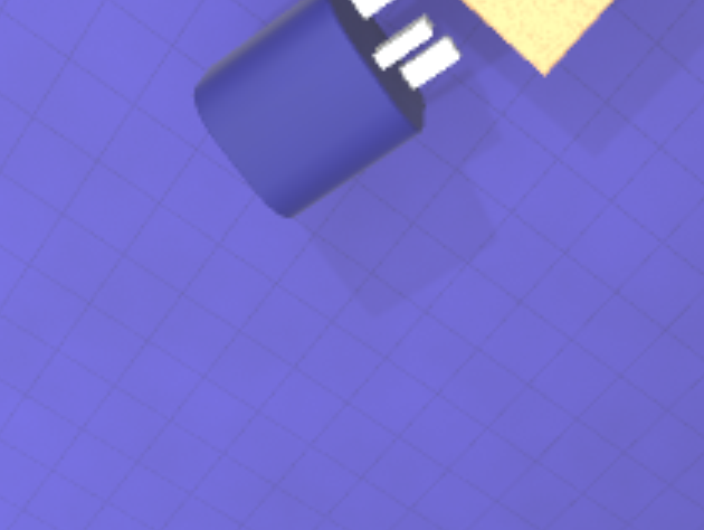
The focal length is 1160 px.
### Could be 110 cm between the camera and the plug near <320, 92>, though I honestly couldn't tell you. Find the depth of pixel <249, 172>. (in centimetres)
about 29.6 cm

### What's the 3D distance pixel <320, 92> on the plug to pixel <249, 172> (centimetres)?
about 2.7 cm

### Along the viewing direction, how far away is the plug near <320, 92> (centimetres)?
about 28.7 cm

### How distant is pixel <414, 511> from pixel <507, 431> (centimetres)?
about 4.5 cm

